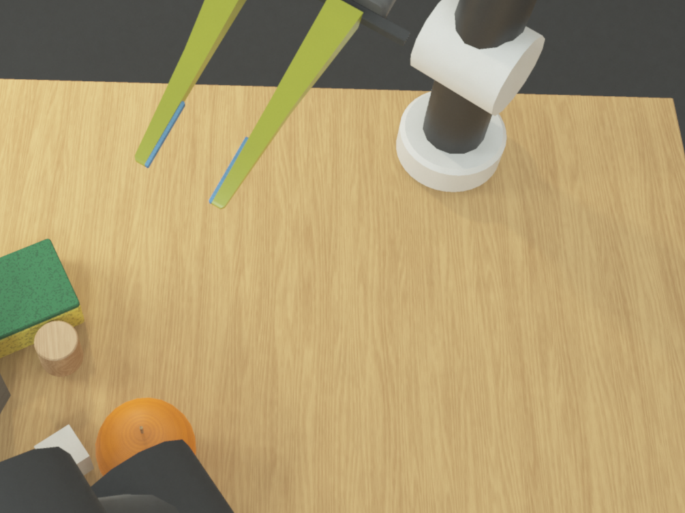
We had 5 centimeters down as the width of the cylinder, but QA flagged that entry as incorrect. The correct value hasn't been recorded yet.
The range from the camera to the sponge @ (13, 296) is 87 centimeters.
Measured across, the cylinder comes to 3 centimeters.
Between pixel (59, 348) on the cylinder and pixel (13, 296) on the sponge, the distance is 6 centimeters.
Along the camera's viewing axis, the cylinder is 85 centimeters out.
